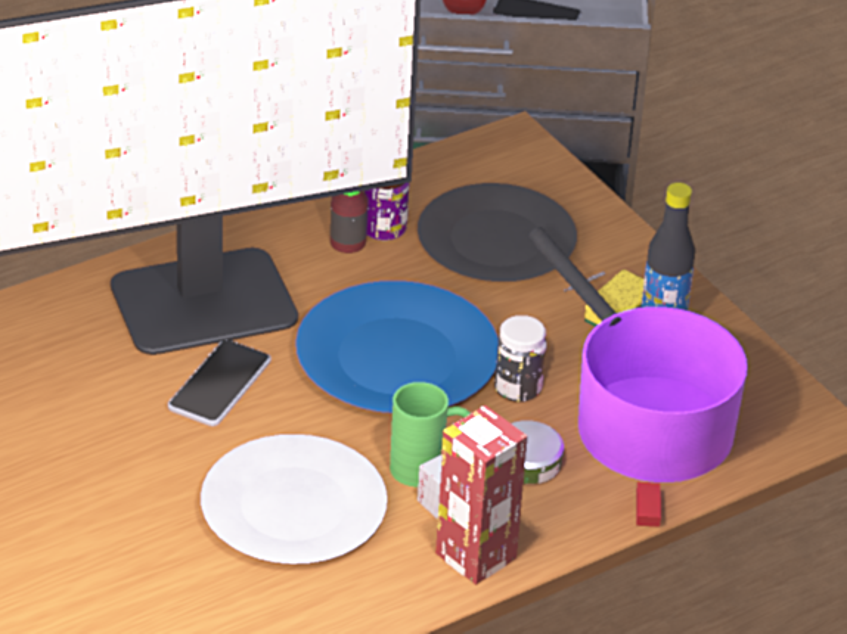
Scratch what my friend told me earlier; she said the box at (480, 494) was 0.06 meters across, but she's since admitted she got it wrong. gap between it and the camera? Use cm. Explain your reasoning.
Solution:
Physical size ≈ 9.4 cm
Endpoints: (441, 491), (521, 499)
Apparent size = √((521 - 441)² + (499 - 491)²) = 80 px
Focal length ≈ 2800 px
Distance = focal length × physical size / apparent size = 2800 × 9.4 / 80 = 329.0 cm
